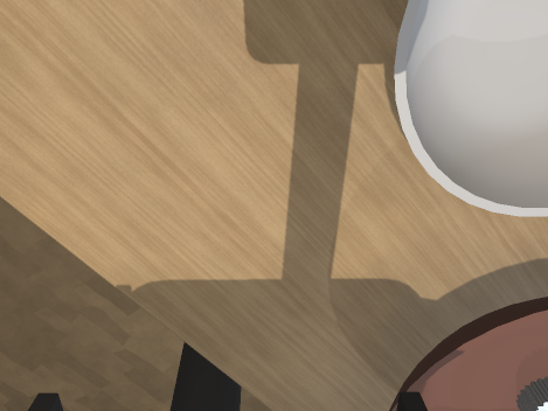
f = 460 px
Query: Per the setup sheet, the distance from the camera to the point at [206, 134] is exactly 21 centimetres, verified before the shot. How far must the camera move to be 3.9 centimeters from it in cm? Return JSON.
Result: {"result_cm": 17.1}
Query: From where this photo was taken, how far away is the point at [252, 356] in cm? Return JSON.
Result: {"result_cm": 27.5}
